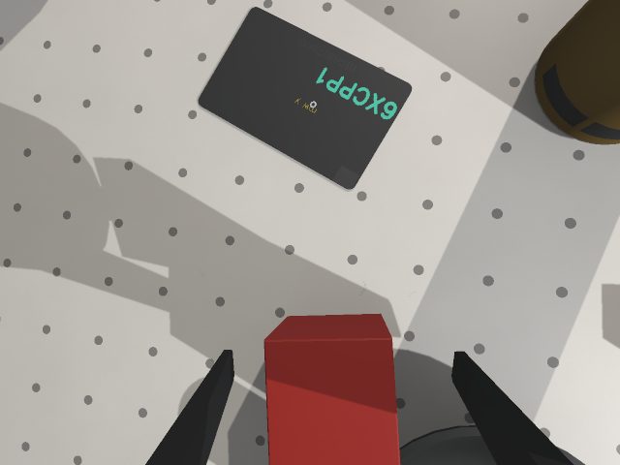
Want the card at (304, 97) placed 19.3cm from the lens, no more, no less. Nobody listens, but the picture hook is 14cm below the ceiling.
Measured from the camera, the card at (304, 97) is 15.2cm away.
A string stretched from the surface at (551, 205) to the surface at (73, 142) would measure 22.3cm.
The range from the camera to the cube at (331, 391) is 10.4cm.
